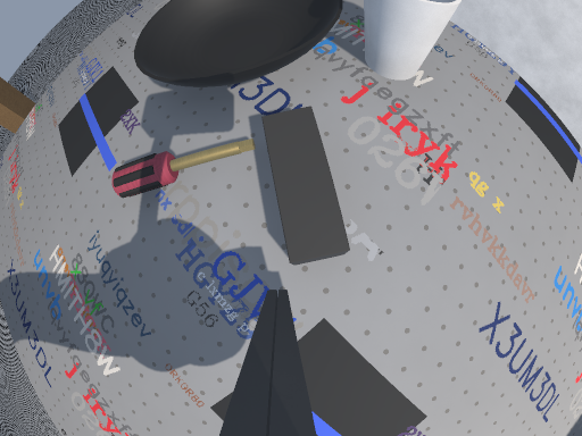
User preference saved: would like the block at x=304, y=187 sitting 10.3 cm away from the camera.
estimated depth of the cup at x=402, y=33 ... 13.1 cm
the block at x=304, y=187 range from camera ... 13.8 cm
